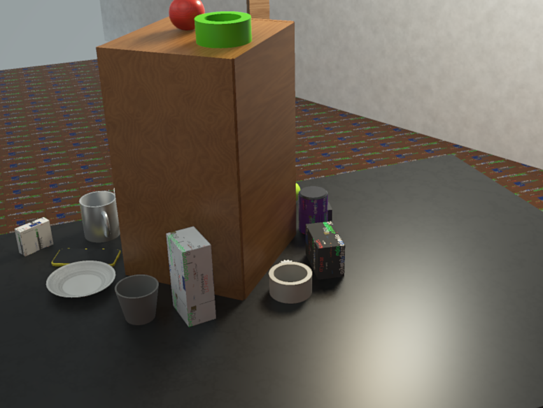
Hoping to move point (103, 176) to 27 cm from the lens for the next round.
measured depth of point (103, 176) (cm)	393
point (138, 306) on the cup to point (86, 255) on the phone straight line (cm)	34
